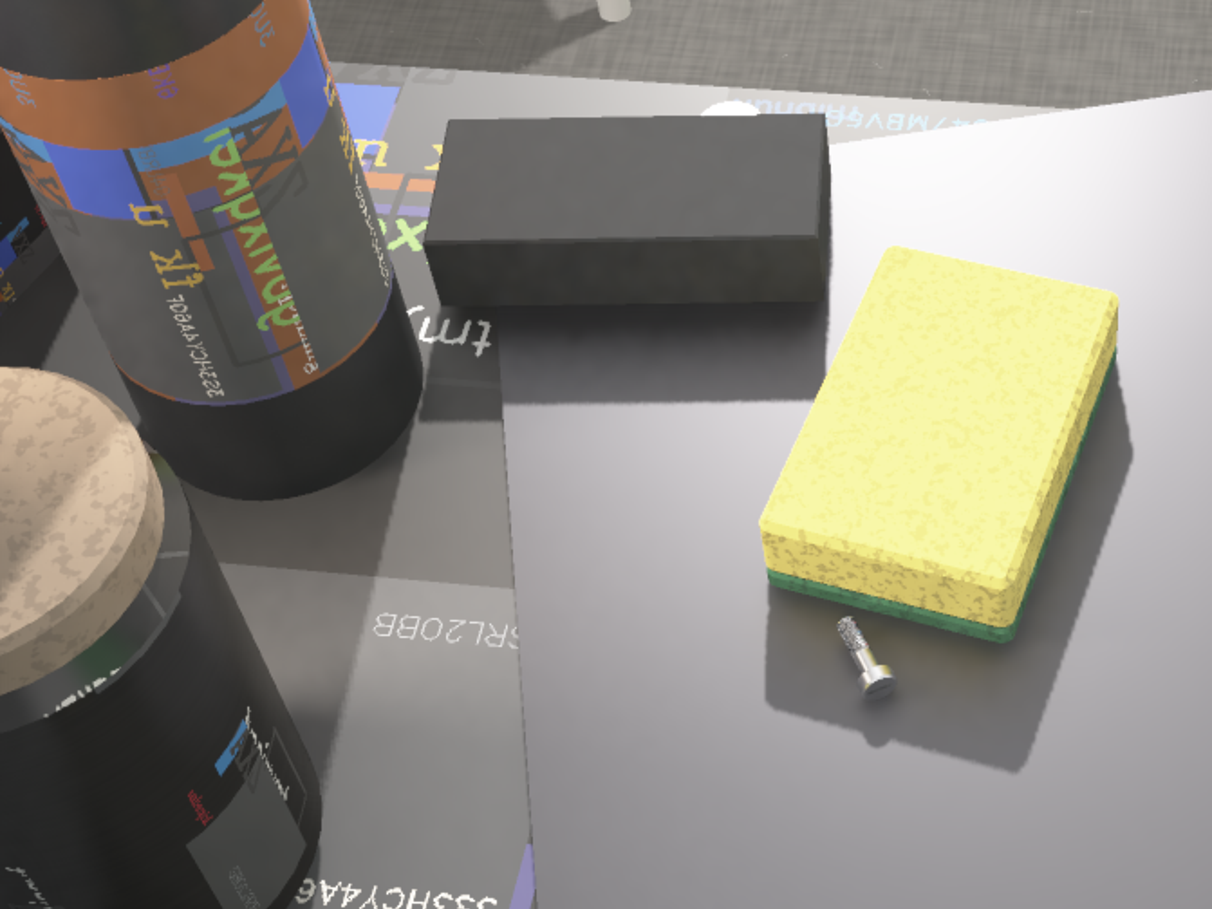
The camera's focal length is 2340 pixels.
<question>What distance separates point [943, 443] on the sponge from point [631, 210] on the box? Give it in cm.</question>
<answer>roughly 12 centimeters</answer>
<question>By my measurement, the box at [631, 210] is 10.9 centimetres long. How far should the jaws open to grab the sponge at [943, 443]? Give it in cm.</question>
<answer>6.7 centimeters</answer>
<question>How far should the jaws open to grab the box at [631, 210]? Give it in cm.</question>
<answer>5.4 centimeters</answer>
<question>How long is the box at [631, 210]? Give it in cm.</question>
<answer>10.9 centimeters.</answer>
